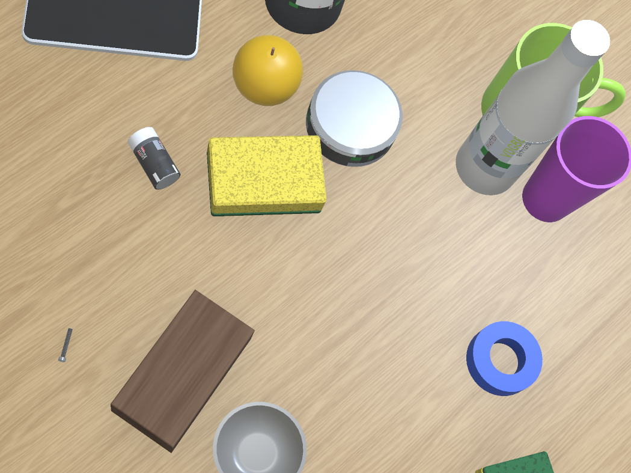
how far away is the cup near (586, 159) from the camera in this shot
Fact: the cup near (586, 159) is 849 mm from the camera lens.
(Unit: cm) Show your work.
Distance = 84.9 cm (as stated)
Answer: 84.9 cm
